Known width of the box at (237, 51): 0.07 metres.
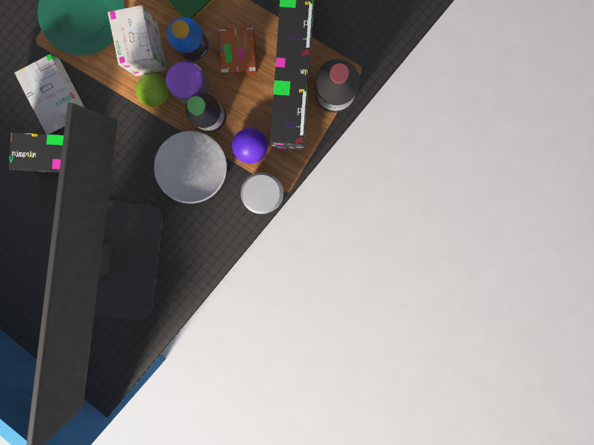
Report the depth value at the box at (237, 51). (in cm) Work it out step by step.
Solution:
Actual span ≈ 7.0 cm (from the question)
Opposite edges: (220, 52), (254, 50)
Span in pixels = √((254 − 220)² + (52 − 50)²) = 34 px
Focal length ≈ 960 px
Distance = focal length × actual span / span in pixels = 960 × 7.0 / 34 = 197.6 cm
